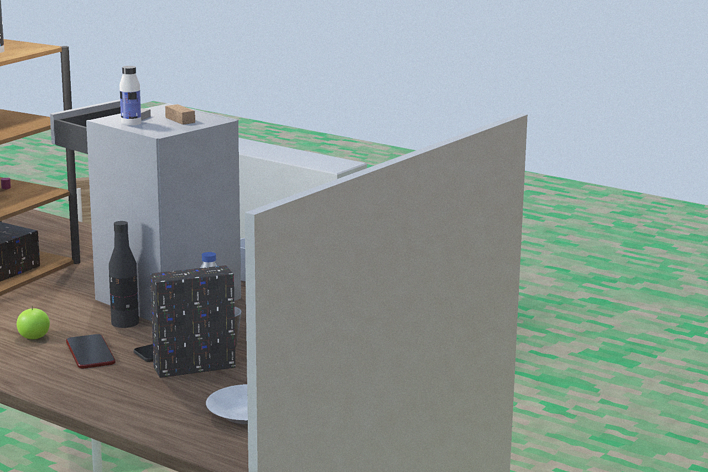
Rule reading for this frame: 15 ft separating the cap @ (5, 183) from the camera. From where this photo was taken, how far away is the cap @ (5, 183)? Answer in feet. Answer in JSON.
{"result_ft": 15}
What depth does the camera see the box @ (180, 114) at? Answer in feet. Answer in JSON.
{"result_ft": 13.5}
